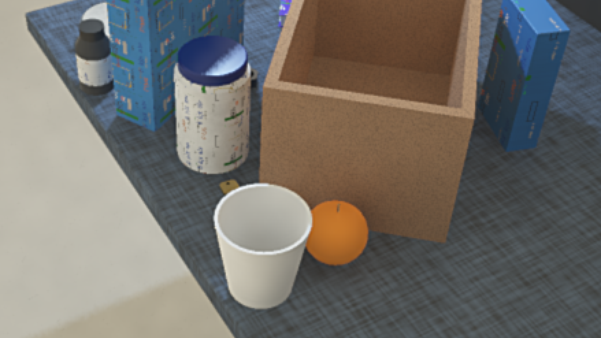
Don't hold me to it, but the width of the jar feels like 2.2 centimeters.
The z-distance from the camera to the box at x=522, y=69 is 103.6 centimeters.
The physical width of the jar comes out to 7.7 centimeters.
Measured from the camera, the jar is 98.5 centimeters away.
